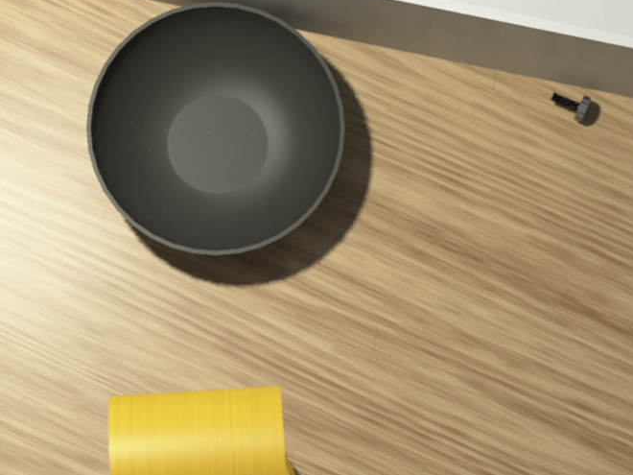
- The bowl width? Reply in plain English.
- I'd say 0.18 meters.
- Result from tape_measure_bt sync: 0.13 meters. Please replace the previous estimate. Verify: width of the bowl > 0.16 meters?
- Nope.
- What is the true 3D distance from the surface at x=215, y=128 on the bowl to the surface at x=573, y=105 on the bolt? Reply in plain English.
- I get 0.19 meters.
